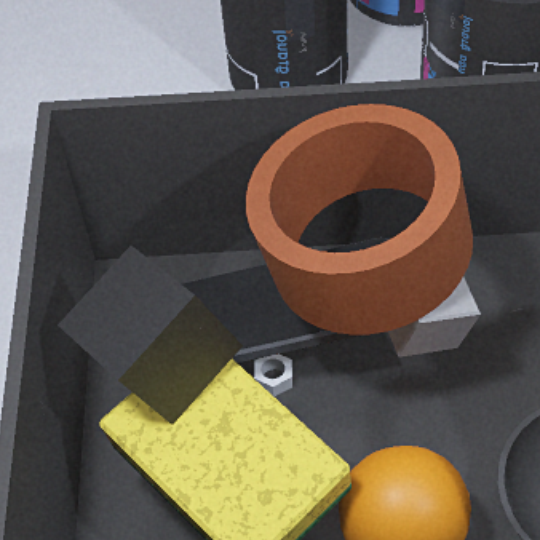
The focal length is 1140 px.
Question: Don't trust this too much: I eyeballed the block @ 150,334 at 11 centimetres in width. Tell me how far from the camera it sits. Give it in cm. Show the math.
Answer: True size ≈ 4.7 cm
Edges: (113, 376), (189, 291)
Apparent size = √((189 - 113)² + (376 - 291)²) = 114 px
Depth = focal length · true size / apparent size = 1140 · 4.7 / 114 = 47.0 cm
